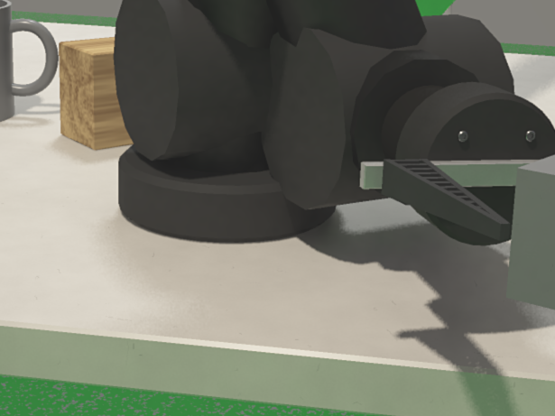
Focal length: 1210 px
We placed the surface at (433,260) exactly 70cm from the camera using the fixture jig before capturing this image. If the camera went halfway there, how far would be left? 35cm
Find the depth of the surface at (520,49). 503.7cm
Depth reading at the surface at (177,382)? 59.7cm
